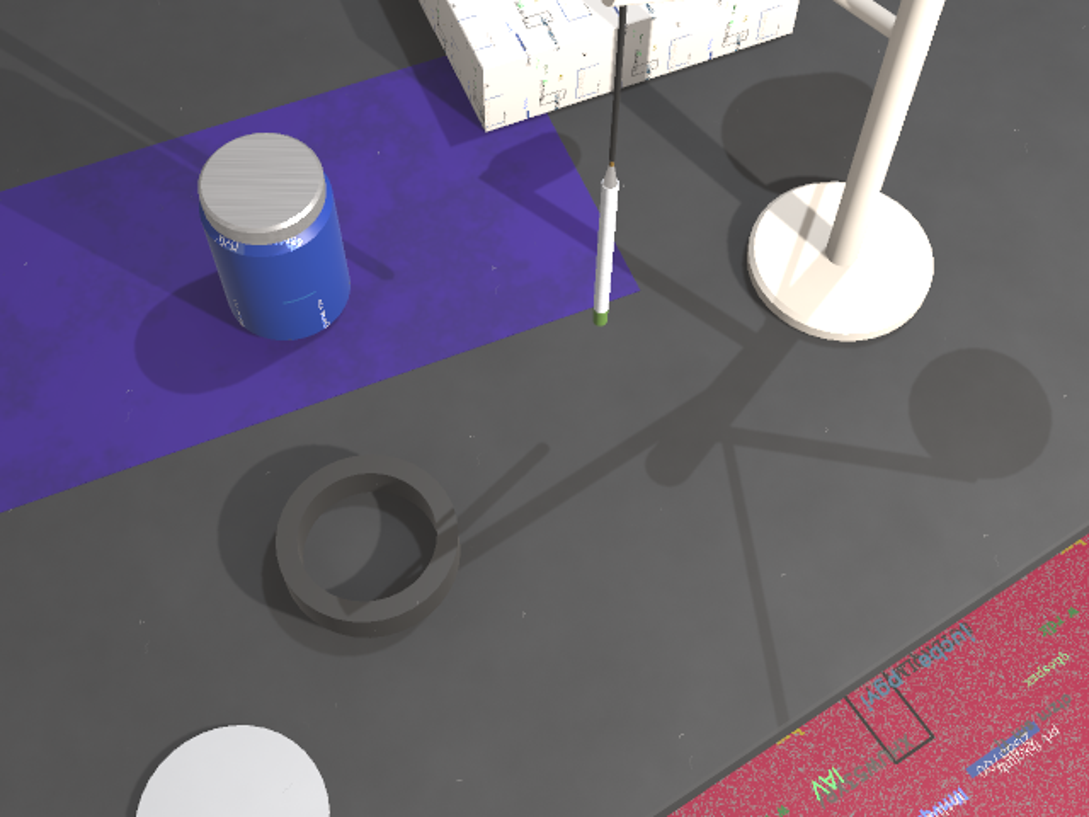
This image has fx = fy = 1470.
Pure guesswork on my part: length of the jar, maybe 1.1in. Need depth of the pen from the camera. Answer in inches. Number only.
28.4

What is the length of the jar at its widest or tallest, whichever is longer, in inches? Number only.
4.9

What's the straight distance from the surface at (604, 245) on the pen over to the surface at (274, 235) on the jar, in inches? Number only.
7.5

